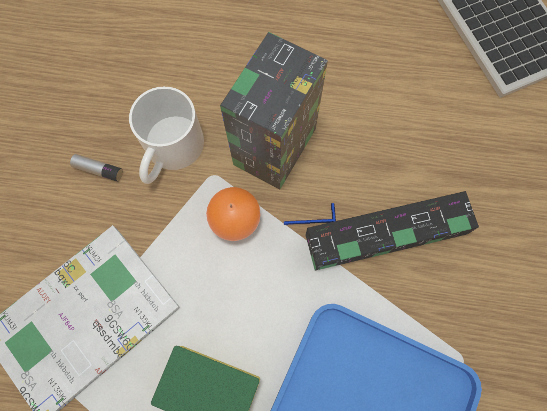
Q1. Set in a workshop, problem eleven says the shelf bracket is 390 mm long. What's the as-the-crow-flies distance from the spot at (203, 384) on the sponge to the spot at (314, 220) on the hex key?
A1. 235 mm

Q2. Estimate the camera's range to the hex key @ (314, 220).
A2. 626 mm

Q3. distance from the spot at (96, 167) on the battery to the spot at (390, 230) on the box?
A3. 379 mm

